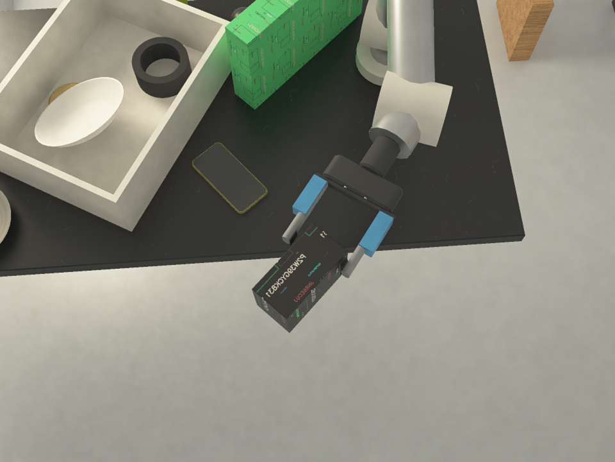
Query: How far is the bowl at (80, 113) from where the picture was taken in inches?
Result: 53.1
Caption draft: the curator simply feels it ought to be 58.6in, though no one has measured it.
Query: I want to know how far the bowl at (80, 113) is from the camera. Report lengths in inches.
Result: 53.1
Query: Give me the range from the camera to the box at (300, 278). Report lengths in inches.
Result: 39.3
